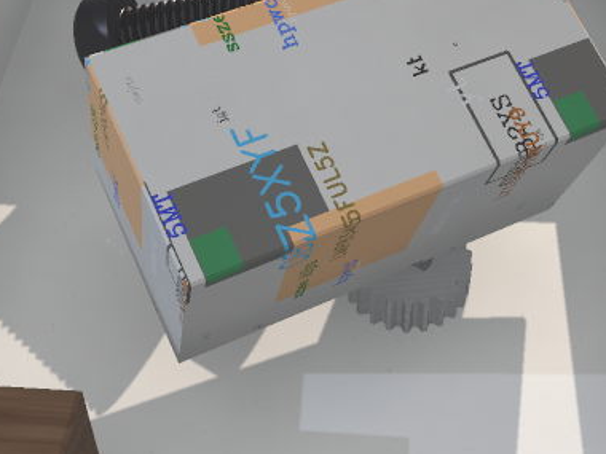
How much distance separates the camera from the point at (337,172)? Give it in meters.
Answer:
~0.279 m.
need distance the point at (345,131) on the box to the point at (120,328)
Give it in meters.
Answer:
~0.109 m.
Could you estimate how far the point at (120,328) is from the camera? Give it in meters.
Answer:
~0.351 m.
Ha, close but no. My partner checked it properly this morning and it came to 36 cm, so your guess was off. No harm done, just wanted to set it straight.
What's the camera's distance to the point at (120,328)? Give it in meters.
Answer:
0.36 m.
